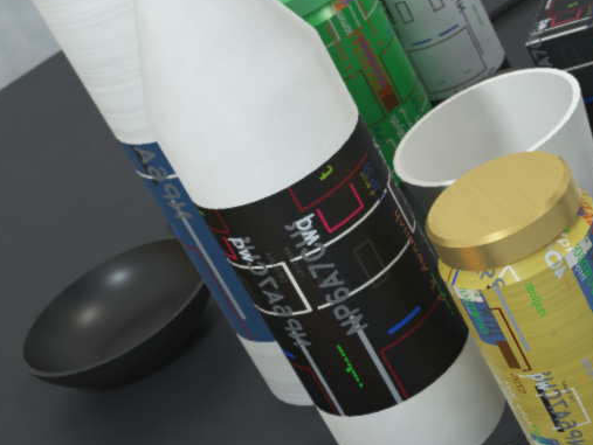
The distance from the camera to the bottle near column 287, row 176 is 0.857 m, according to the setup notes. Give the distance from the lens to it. The depth is 0.857 m.
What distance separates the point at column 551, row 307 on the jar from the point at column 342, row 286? I get 0.12 m.
